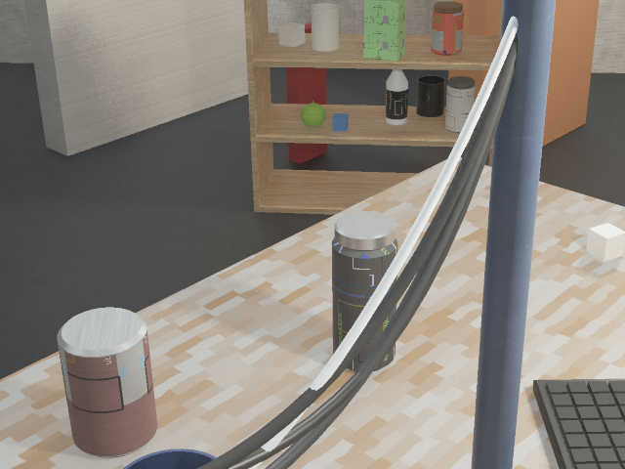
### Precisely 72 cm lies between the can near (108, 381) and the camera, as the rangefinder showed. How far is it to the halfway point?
Going by the figure you gave, it's 36 cm.

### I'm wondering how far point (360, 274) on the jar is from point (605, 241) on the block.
Straight line: 33.3 cm.

